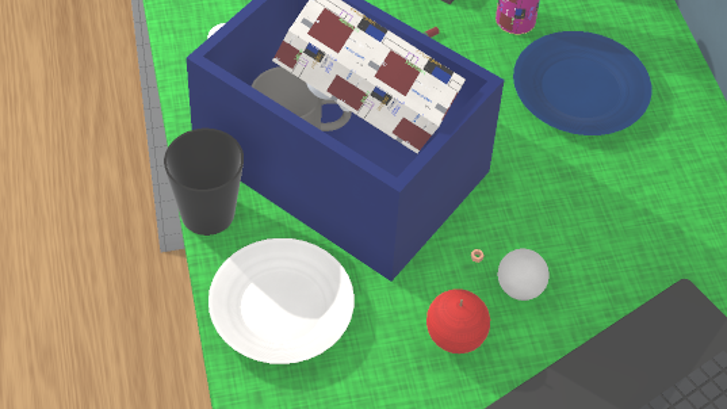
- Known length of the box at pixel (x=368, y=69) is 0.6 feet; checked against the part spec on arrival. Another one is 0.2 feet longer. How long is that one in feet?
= 0.8
